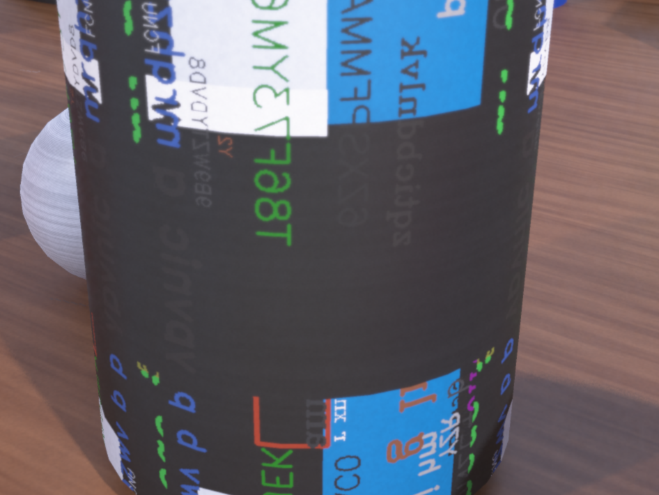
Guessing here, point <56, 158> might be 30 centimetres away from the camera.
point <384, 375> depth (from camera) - 14 centimetres
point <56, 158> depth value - 22 centimetres
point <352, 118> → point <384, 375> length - 4 centimetres
